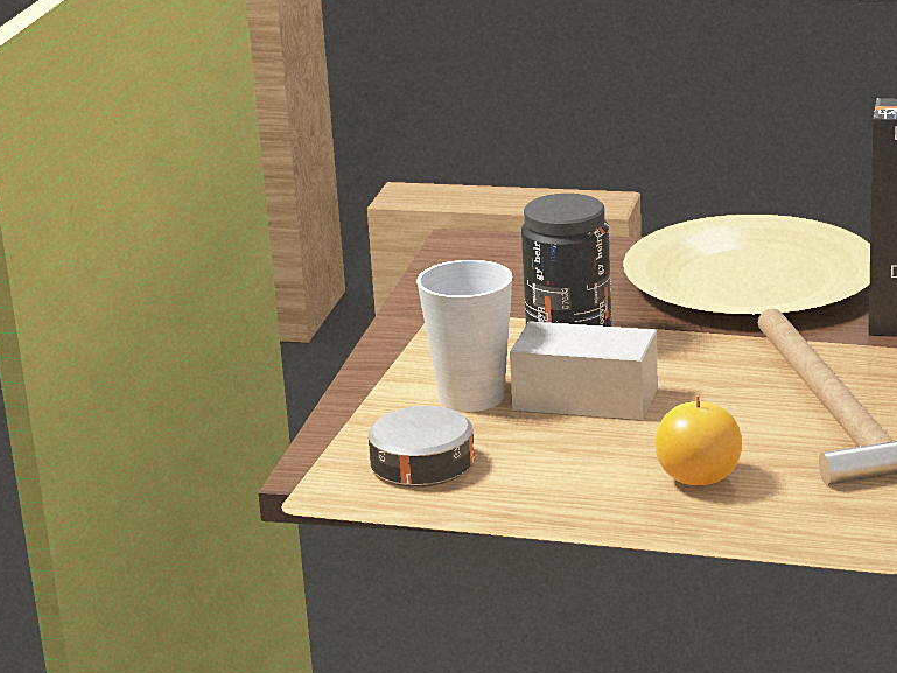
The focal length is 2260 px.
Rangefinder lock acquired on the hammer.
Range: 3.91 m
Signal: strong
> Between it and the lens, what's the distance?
3.91 m
